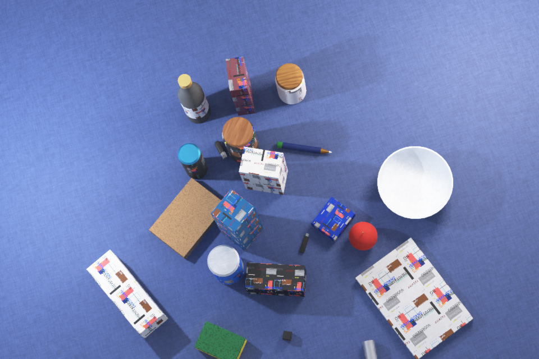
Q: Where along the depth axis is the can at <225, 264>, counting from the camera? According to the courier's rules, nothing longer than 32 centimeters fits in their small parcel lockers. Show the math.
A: Actual size ≈ 7.3 cm
Endpoints: (212, 272), (240, 256)
Size in the image = √((240 - 212)² + (272 - 256)²) = 32 px
Focal length ≈ 1220 px
Depth = focal length · actual size / size in the image = 1220 · 7.3 / 32 = 278.3 cm
